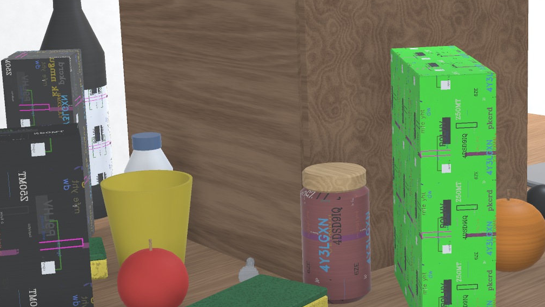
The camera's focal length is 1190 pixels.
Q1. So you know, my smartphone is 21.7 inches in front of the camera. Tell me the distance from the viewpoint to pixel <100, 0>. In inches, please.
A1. 152.8

